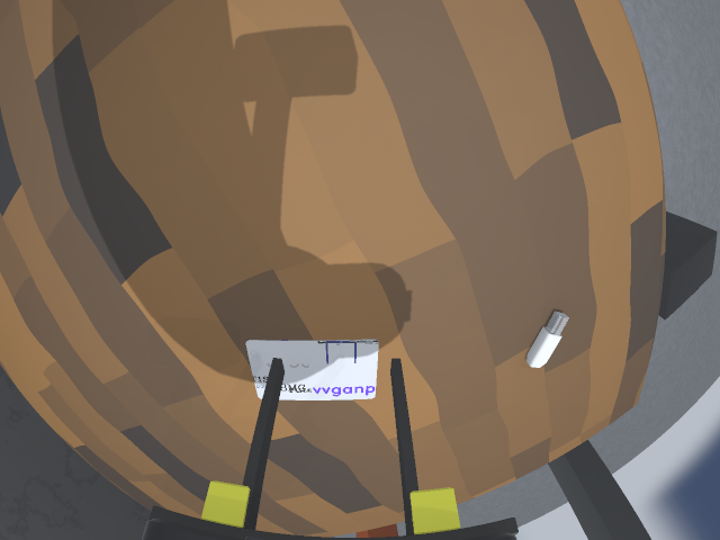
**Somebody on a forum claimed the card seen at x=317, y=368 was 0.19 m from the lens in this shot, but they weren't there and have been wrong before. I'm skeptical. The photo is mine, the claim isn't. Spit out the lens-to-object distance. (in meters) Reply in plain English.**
Looks like 0.2 m.

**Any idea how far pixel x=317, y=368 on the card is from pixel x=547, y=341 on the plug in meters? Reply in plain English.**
Roughly 0.166 m.

